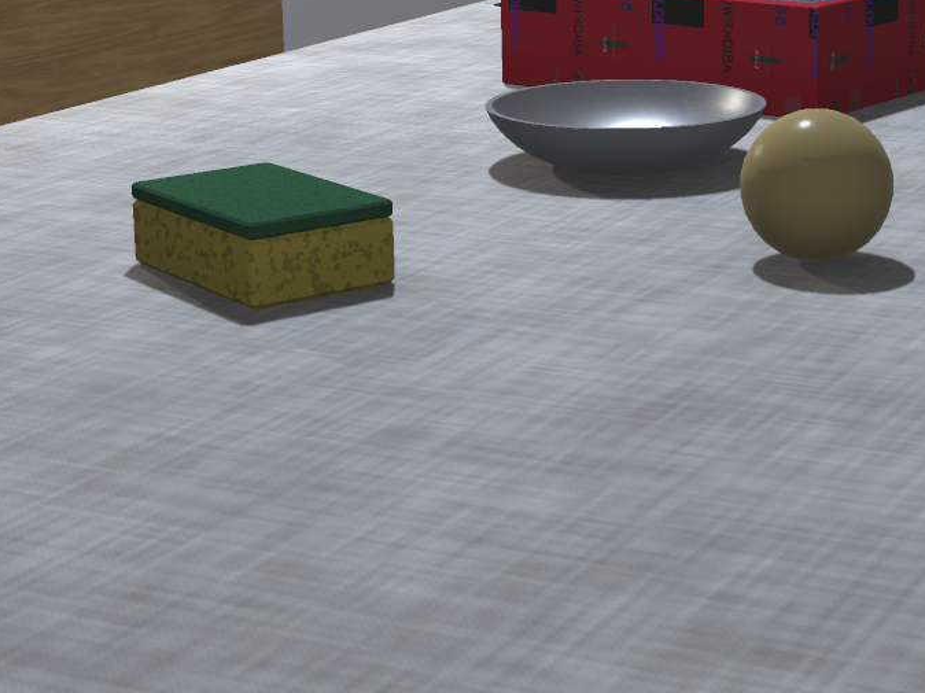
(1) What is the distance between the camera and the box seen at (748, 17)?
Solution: roughly 1.146 m
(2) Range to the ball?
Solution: roughly 0.826 m
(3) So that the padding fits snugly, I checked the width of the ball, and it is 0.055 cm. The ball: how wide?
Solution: 0.055 cm can't be right. It looks like about 0.055 m.
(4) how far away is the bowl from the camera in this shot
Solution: roughly 1.085 m
